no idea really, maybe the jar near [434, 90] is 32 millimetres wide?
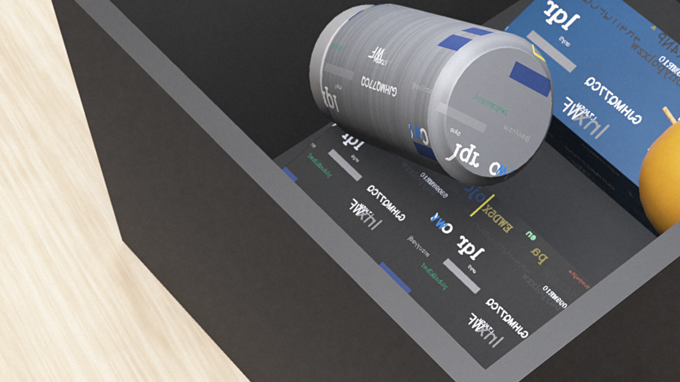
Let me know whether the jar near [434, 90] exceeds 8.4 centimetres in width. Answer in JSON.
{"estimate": false}

